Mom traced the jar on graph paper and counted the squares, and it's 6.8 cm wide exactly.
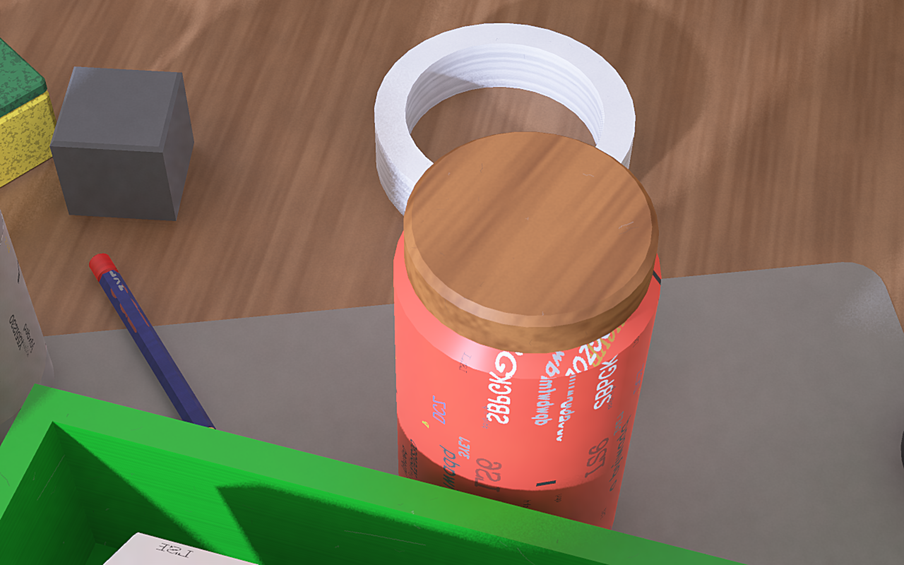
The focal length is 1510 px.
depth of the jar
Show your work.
Actual size = 6.8 cm (given)
Opposite edges: (394, 293), (649, 345)
Size in the image = √((649 - 394)² + (345 - 293)²) = 260 px
Distance from the camera = focal length · actual size / size in the image = 1510 · 6.8 / 260 = 39.5 cm
